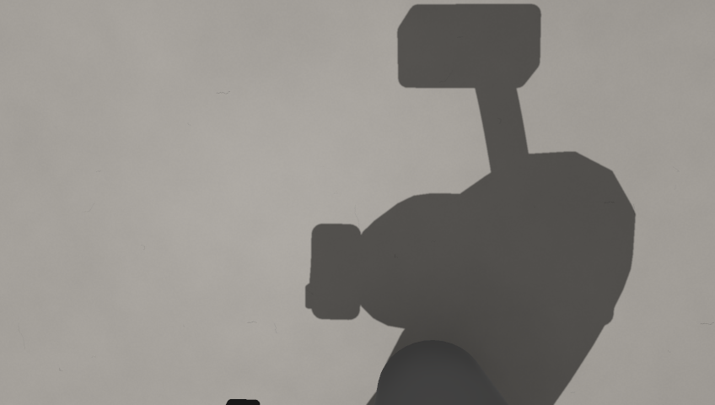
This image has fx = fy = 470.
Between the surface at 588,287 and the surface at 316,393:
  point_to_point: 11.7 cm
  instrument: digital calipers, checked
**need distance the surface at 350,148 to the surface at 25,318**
~15.1 cm.

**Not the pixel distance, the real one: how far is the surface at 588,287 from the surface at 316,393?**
11.7 cm.

